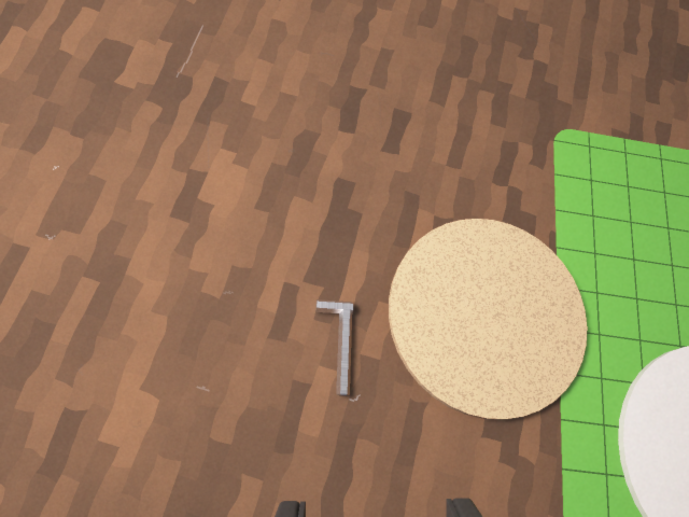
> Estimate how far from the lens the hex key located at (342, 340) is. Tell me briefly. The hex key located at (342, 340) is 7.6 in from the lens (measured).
The depth is 7.6 in.
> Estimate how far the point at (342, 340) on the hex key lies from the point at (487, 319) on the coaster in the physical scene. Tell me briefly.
I get 2.2 in.
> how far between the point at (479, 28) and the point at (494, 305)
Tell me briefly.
Straight line: 5.3 in.
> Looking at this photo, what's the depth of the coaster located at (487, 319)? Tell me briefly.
8 in.
